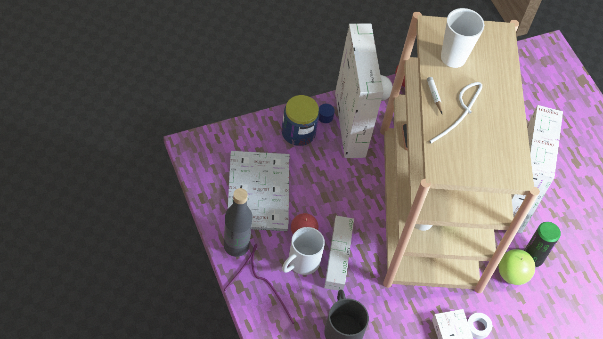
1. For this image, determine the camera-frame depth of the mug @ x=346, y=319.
220 cm, roughly.
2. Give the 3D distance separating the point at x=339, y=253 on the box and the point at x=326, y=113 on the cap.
About 40 cm, straight-line.
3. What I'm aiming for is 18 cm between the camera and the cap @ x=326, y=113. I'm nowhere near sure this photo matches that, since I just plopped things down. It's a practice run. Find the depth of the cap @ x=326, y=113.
The camera is 247 cm from the cap @ x=326, y=113.
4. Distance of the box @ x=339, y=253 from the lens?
It's 225 cm away.
